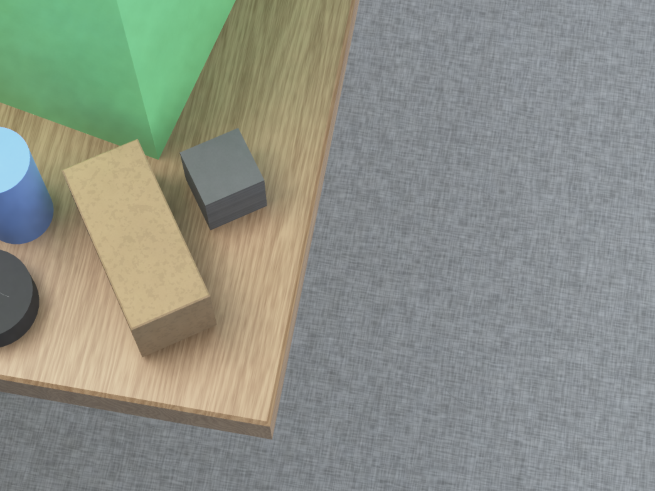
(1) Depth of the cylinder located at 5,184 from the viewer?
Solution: The depth is 71.2 cm.
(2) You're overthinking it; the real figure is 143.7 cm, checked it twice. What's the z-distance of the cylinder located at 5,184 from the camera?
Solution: You said it's 143.7 cm.
